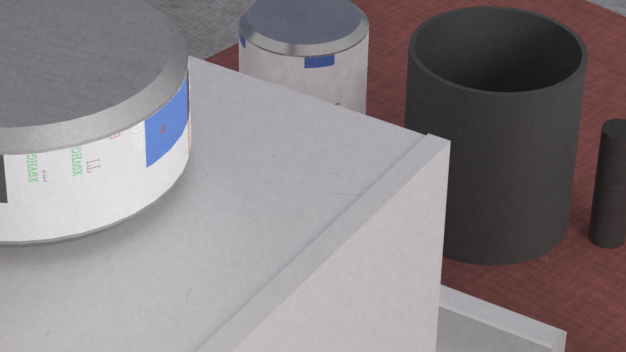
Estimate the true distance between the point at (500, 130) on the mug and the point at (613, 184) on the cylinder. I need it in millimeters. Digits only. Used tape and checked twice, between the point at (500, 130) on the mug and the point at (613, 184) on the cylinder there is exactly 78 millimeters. 78
